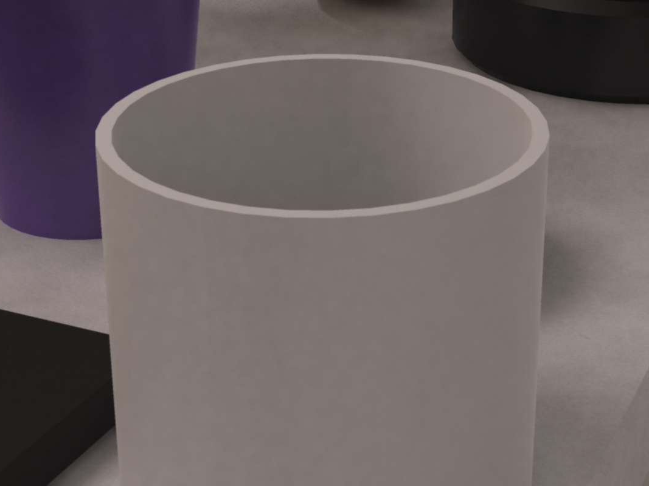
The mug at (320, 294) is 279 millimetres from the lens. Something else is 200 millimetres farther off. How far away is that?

479 millimetres

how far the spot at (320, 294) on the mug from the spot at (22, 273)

178 millimetres

